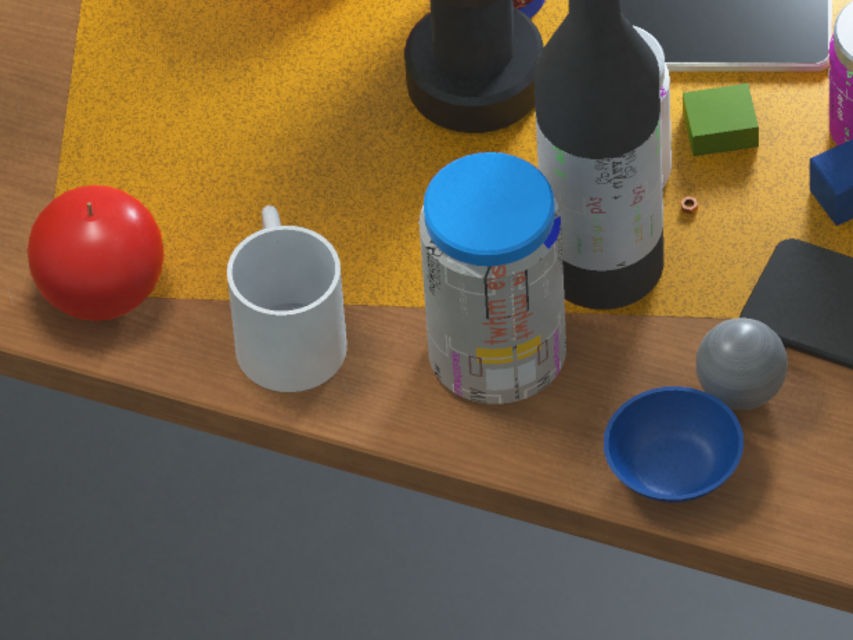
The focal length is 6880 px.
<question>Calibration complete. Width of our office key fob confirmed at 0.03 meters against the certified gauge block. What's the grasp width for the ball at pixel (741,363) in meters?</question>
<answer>0.06 meters, roughly.</answer>
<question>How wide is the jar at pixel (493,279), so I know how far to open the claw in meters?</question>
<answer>Roughly 0.08 meters.</answer>
